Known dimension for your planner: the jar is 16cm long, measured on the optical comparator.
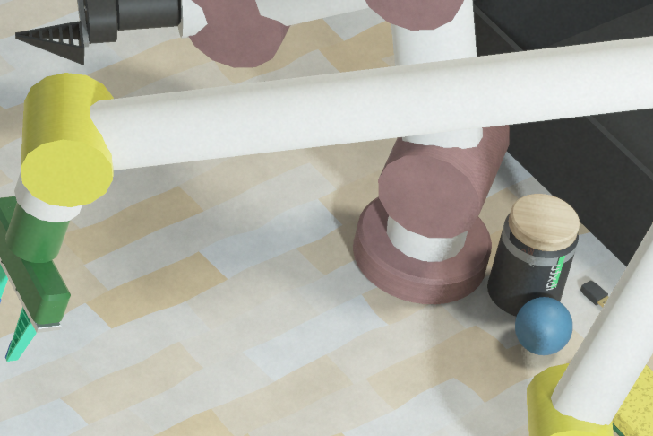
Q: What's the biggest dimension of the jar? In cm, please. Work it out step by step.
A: Physical size: about 16.0 cm (your figure)
No estimate is needed, so the answer is 16.0 cm.
